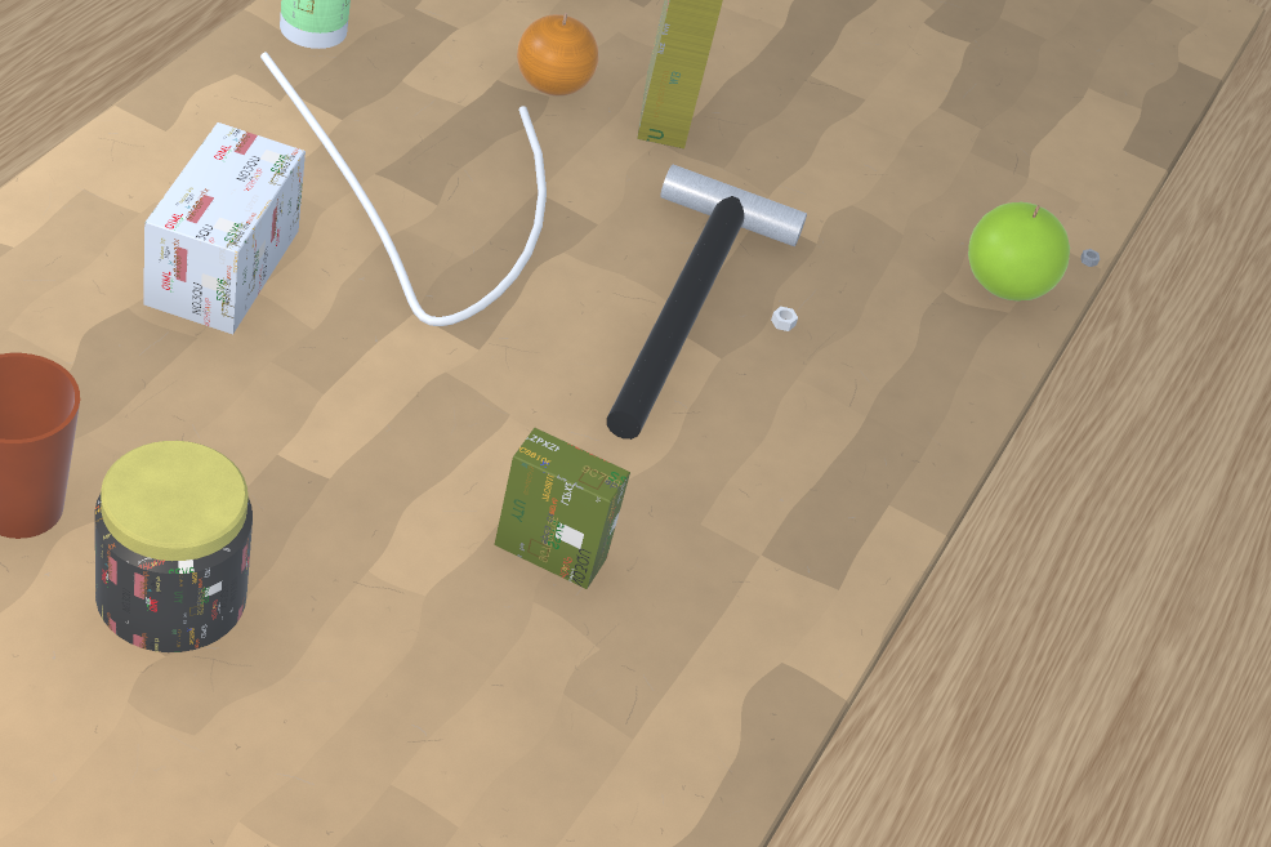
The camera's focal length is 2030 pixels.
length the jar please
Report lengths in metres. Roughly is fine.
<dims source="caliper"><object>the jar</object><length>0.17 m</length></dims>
Along its longest axis, the jar measures 0.17 m.
